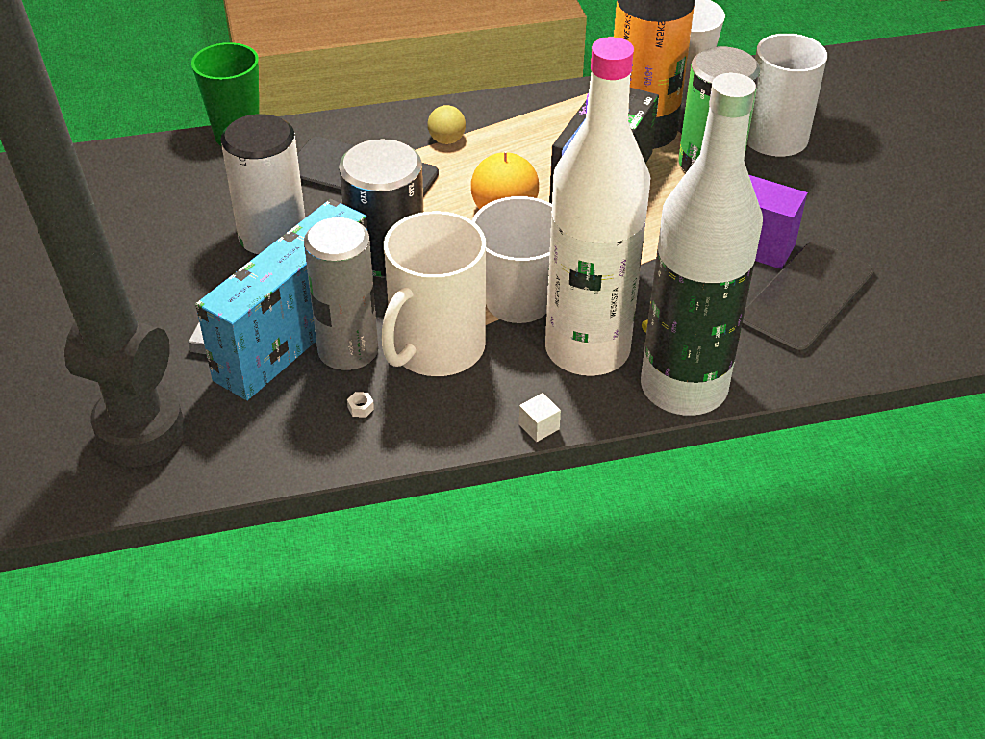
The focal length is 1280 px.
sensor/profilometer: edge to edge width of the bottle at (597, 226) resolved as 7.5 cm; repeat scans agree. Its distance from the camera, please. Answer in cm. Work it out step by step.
Actual size = 7.5 cm (as stated)
Opposite edges: (552, 203), (647, 208)
Apparent size = √((647 - 552)² + (208 - 203)²) = 95 px
Distance = focal length · actual size / apparent size = 1280 · 7.5 / 95 = 101.1 cm
